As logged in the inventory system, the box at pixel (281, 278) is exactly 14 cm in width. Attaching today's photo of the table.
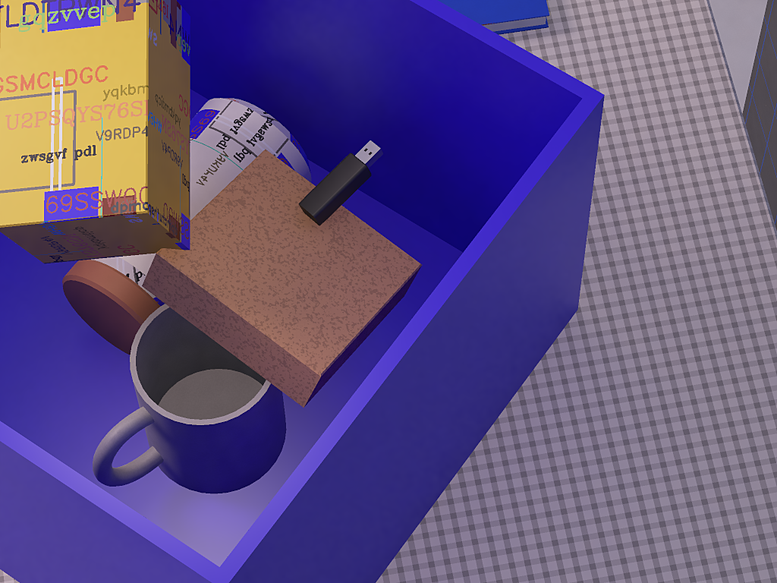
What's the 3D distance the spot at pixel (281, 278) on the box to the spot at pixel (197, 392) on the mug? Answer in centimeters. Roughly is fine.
16 cm

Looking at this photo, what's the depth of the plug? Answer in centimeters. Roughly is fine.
162 cm

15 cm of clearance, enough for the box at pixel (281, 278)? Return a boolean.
true

